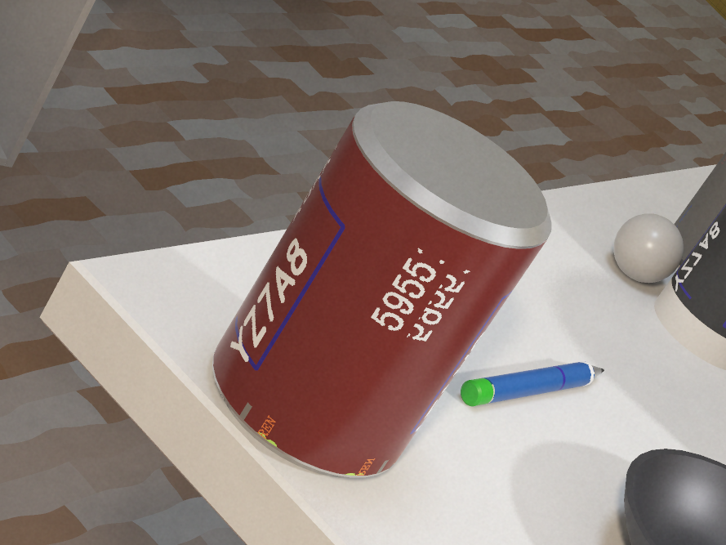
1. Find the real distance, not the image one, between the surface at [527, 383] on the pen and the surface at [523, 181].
The distance is about 13.7 cm.
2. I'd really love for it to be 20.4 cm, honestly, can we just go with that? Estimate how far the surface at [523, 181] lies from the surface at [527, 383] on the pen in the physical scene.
It comes to 13.7 cm.
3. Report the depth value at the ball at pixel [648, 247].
The ball at pixel [648, 247] sits about 85.9 cm away.
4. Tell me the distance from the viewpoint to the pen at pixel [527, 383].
Close to 72.1 cm.
